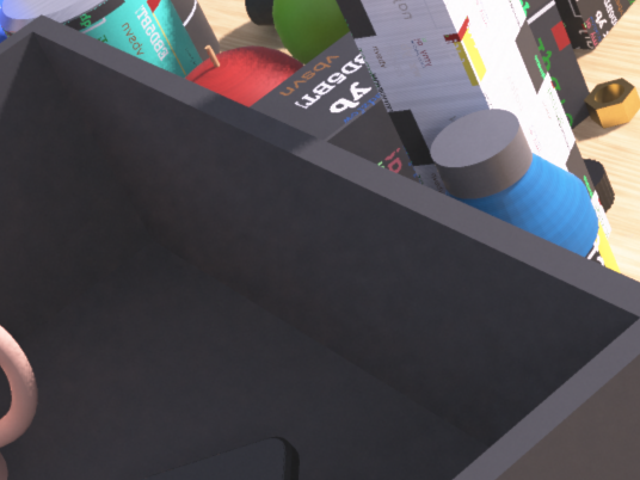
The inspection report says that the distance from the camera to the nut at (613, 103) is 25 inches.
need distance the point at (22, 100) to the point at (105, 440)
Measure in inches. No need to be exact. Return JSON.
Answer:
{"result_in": 5}
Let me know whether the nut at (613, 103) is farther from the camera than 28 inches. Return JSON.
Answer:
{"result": false}
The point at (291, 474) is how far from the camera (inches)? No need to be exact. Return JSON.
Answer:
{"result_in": 20}
